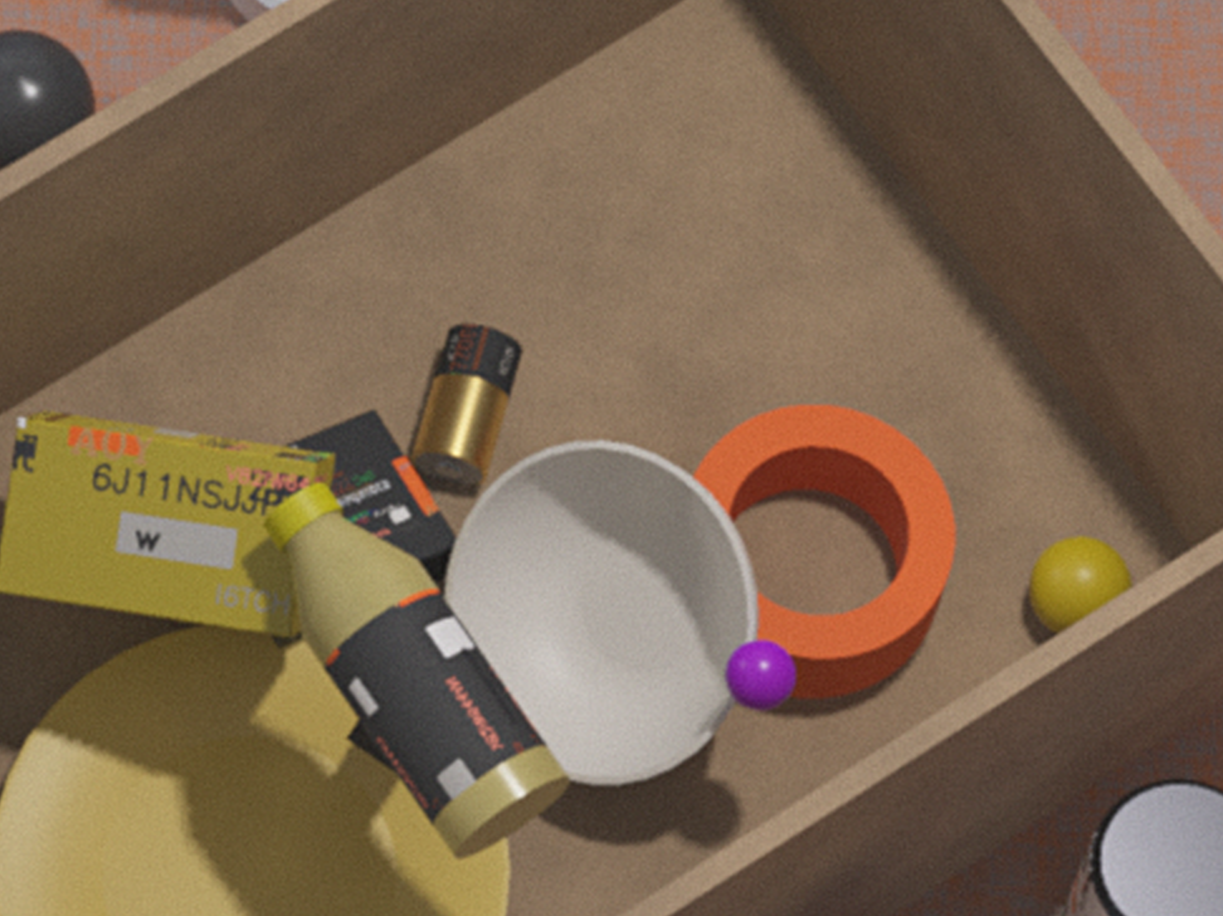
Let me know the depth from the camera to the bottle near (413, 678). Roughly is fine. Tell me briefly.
It's 268 centimeters away.
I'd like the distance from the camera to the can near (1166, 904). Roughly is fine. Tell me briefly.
The depth is 271 centimeters.
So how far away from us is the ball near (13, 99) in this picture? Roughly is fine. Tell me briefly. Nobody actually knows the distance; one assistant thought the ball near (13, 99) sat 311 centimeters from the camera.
Depth: 289 centimeters.
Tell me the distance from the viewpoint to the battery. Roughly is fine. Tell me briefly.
I'd say 287 centimeters.
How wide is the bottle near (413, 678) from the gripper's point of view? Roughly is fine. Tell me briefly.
Something like 5 centimeters.
